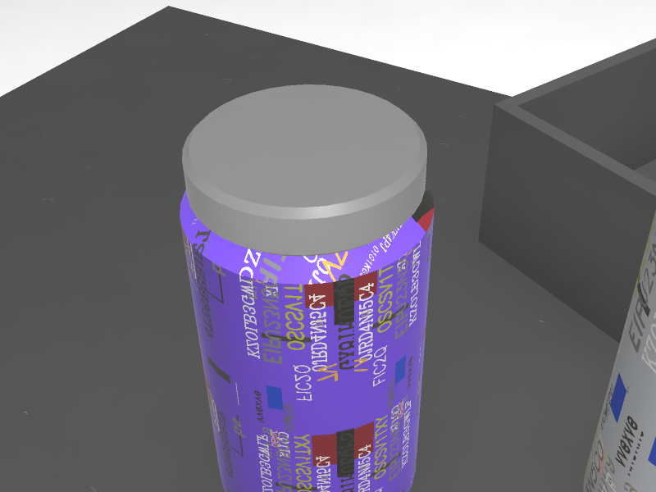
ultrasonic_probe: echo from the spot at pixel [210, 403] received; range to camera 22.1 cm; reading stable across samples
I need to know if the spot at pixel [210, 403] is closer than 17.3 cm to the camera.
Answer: no
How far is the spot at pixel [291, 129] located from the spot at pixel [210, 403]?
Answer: 7.7 cm
